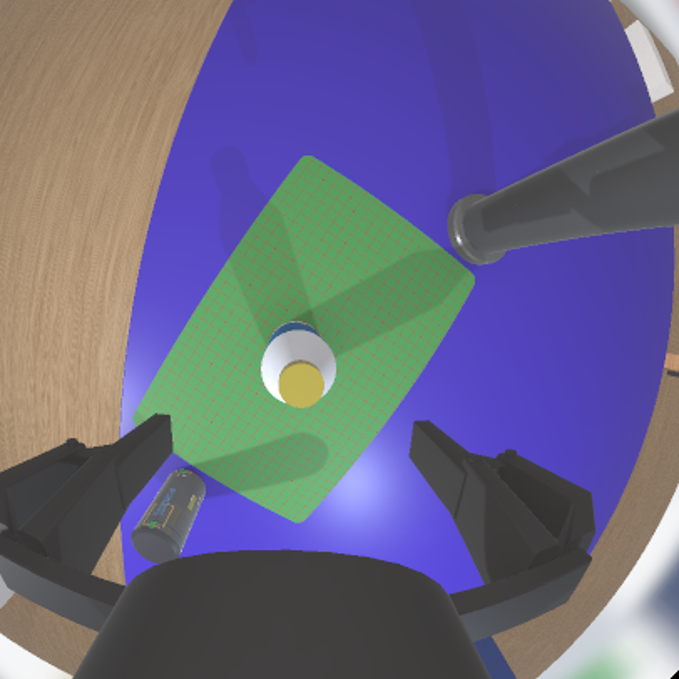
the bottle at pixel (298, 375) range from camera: 20.9cm.
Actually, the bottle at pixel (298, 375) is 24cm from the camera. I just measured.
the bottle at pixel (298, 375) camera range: 24cm.
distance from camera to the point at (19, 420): 119.7cm.
